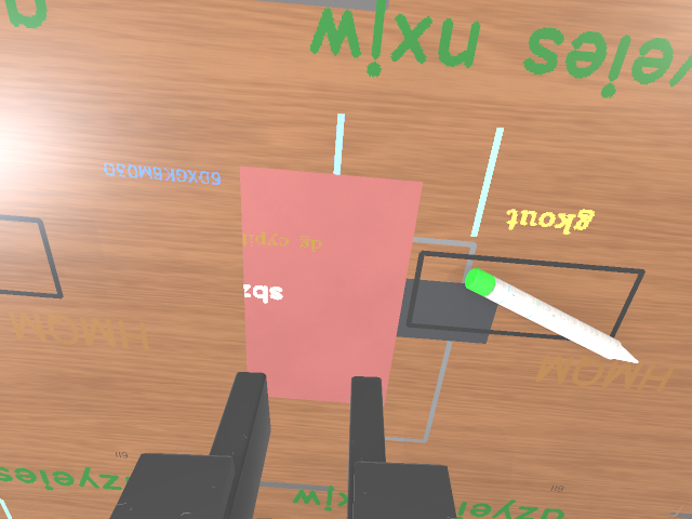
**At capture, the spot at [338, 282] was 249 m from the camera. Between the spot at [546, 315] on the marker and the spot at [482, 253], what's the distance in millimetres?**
48 millimetres

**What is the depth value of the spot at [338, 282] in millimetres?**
About 249 millimetres, going by the photo. Is 249 m a typo?

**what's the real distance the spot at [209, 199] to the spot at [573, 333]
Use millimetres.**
206 millimetres

